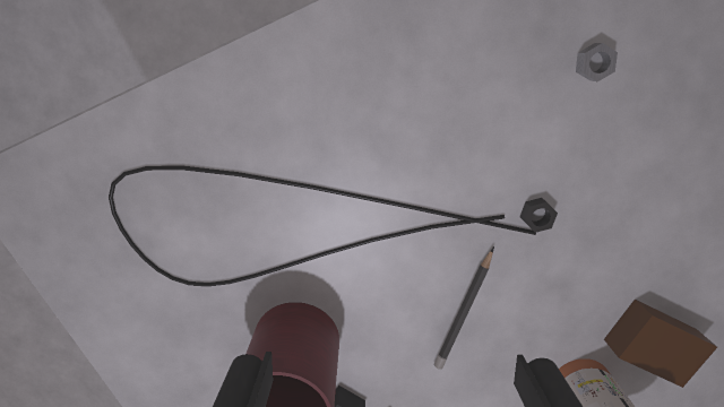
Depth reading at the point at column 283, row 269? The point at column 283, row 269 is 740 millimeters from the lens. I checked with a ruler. 740 millimeters, going by the figure you gave.
